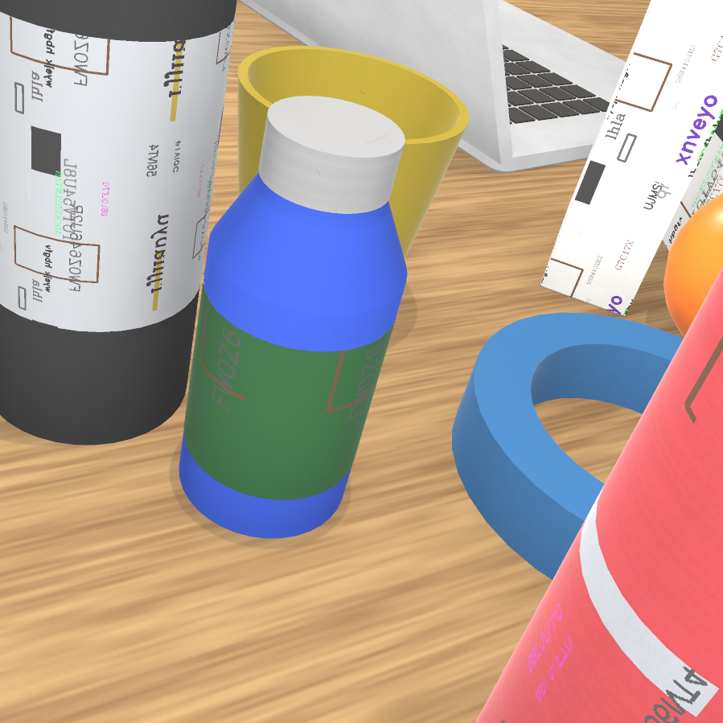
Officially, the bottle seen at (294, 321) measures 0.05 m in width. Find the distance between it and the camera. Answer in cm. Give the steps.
Real size = 5.0 cm (given)
Edge pixels: (200, 304), (392, 331)
Size in the image = √((392 − 200)² + (331 − 304)²) = 194 px
Focal length ≈ 880 px
Distance = focal length × real size ÷ size in the image = 880 × 5.0 ÷ 194 = 22.7 cm
